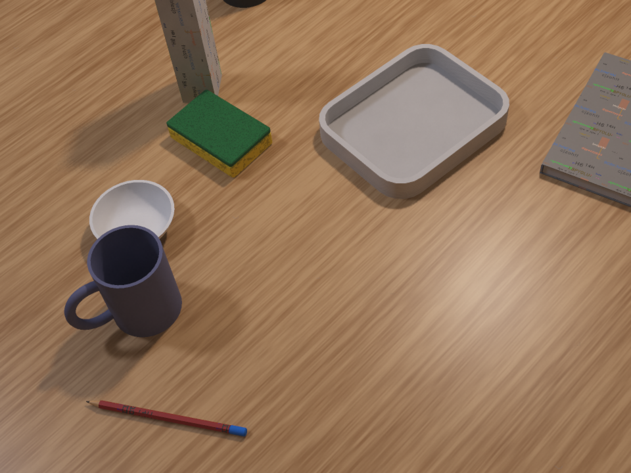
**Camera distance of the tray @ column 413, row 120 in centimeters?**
94.4

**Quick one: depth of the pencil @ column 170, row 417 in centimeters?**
76.1

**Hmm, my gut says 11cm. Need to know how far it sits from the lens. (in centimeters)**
76.1

